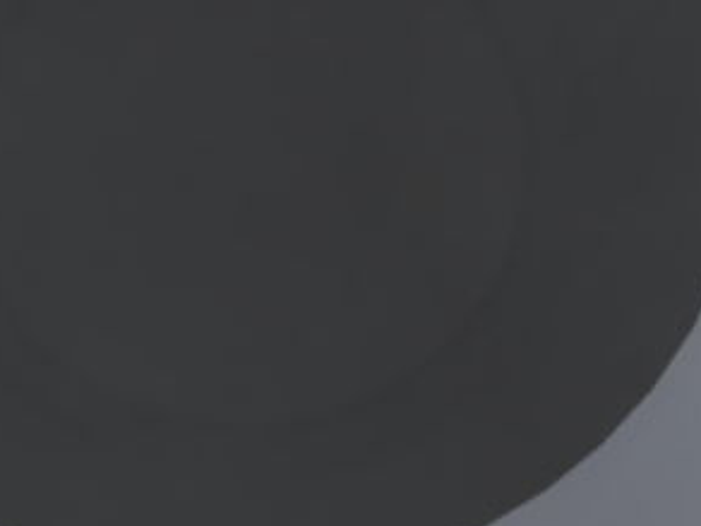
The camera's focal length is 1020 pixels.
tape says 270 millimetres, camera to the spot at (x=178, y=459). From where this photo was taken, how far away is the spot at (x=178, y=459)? 270 millimetres
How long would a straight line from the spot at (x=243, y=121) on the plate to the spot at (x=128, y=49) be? 31 millimetres
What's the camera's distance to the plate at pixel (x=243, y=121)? 234 millimetres
